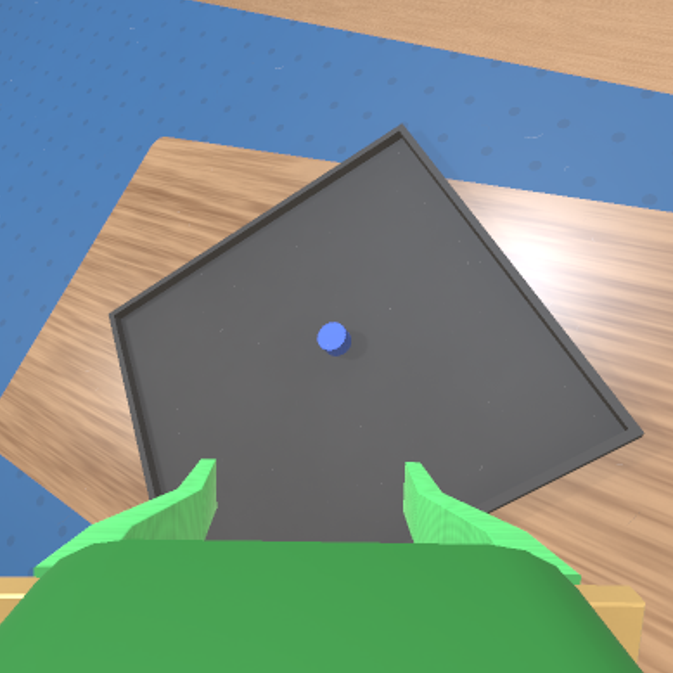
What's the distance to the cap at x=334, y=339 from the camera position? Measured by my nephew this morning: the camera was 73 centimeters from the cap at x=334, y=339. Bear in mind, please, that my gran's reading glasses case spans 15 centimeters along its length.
73 centimeters
